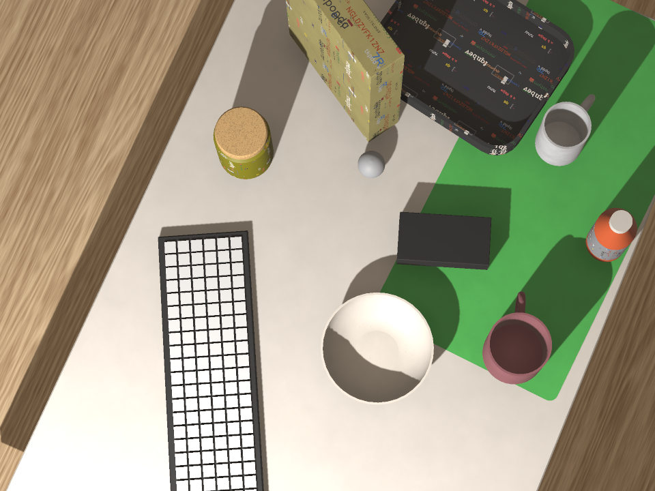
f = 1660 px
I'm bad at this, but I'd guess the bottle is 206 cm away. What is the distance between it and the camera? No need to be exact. The depth of the bottle is 228 cm.
